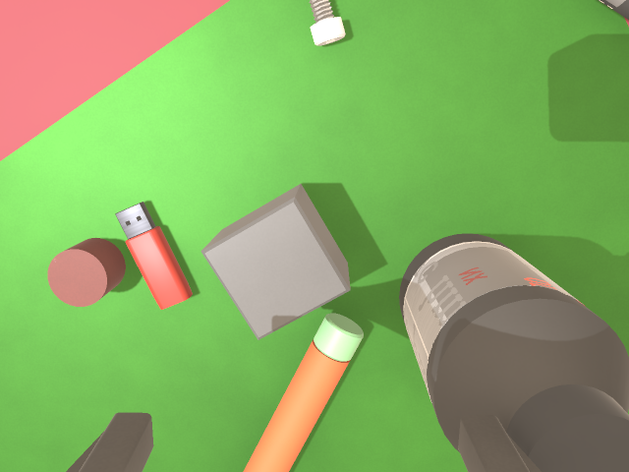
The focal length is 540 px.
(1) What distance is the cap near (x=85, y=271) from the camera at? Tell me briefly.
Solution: Relative to the camera, the cap near (x=85, y=271) sits at a depth of 8.6 inches.
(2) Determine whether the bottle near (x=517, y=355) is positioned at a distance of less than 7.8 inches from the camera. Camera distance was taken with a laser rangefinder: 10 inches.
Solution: No.
